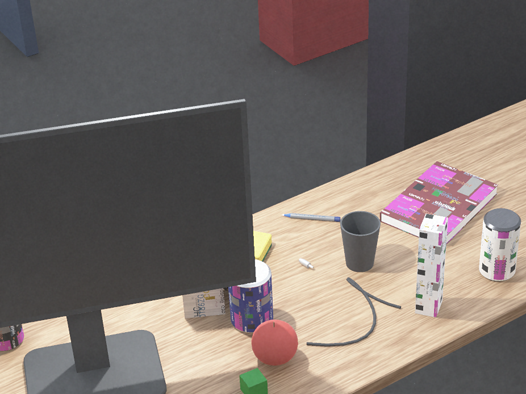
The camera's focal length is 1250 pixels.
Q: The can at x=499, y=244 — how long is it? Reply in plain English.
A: I'd say 0.13 m.
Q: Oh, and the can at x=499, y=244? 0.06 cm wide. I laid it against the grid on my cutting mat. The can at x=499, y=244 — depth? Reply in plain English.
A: It's roughly 2.2 m from the lens.
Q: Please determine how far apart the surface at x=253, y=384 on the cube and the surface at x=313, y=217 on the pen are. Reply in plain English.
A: About 0.48 m apart.
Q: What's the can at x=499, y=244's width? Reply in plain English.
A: 0.06 cm can't be right. It looks like about 0.06 m.
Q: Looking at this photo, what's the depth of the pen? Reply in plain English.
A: 2.39 m, roughly.
